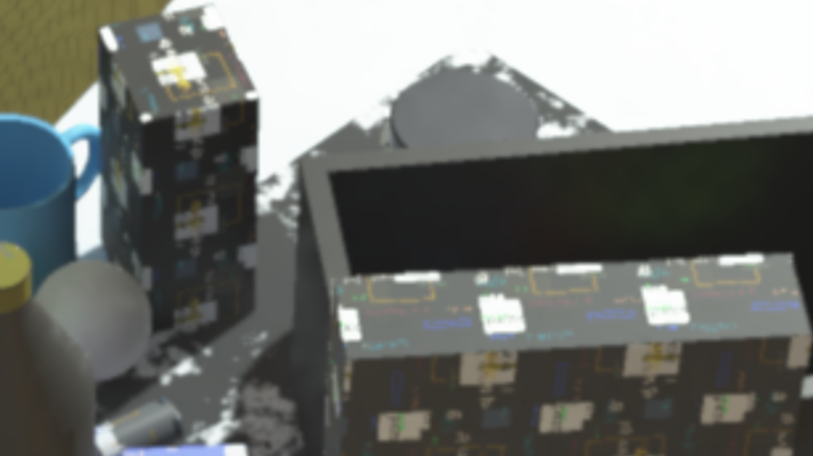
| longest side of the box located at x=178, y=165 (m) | 0.18 |
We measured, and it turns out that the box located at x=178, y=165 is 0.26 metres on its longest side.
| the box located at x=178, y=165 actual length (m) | 0.26 |
